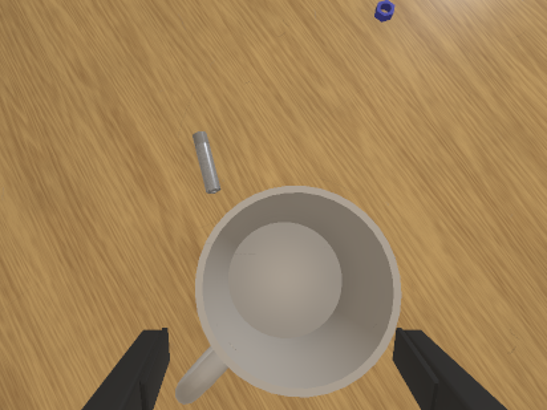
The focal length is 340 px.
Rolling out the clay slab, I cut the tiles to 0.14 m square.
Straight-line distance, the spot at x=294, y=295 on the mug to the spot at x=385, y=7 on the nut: 0.23 m.
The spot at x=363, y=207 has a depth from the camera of 0.239 m.
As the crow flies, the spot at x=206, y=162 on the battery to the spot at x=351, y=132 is 0.108 m.
